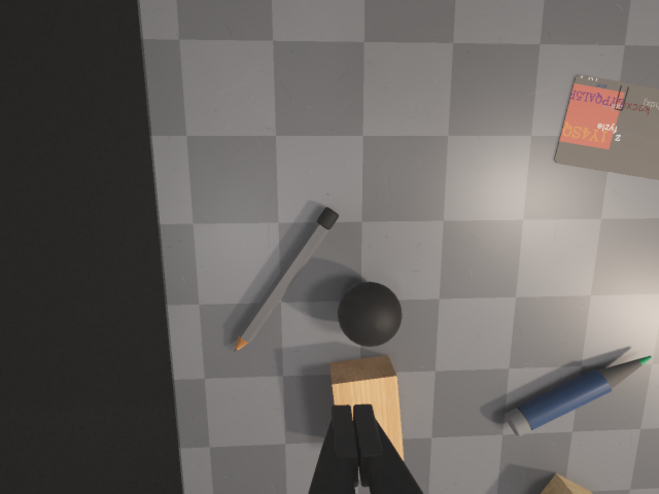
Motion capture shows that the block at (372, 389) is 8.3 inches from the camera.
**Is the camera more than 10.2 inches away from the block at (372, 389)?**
No.

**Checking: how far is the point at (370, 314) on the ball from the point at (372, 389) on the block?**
Approximately 1.8 inches.

